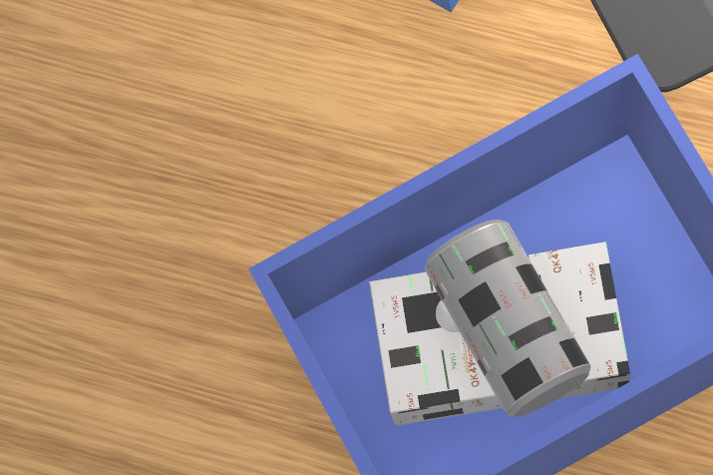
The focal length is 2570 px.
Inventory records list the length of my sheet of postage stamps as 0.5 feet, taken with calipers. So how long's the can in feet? 0.4
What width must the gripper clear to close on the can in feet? 0.2
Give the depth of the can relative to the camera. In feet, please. 5.6
